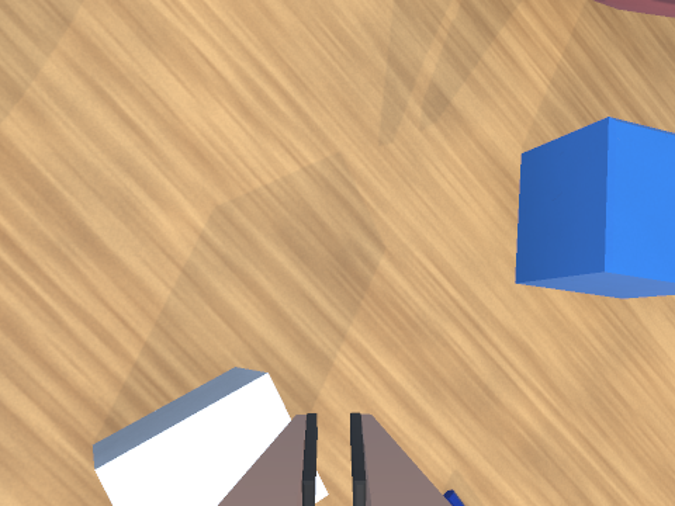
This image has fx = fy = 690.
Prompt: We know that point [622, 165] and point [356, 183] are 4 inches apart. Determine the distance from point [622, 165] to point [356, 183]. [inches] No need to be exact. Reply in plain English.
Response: Point [622, 165] and point [356, 183] are 4 inches apart.

